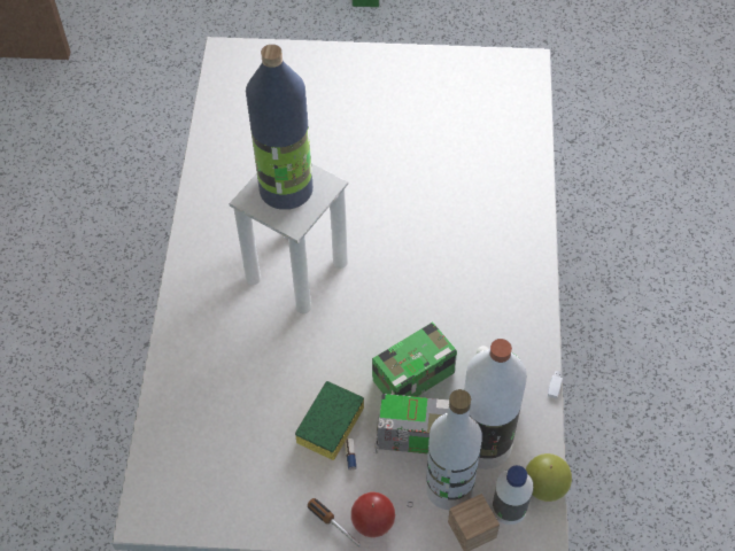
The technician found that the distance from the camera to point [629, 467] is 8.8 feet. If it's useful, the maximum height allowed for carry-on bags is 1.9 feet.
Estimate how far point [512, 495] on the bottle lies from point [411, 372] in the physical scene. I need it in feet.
0.9 feet
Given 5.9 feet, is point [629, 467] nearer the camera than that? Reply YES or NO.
NO
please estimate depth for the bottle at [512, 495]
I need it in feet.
5.7 feet
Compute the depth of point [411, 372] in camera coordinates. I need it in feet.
6.2 feet
